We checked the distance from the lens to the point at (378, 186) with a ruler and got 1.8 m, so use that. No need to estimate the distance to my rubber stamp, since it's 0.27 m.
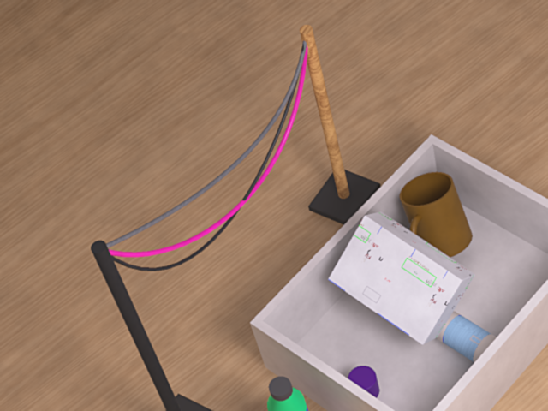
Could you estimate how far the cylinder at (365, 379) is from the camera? 1.62 m
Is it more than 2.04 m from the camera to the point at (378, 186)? Nope
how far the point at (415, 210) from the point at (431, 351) 0.15 m
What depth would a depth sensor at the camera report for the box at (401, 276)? 1.61 m
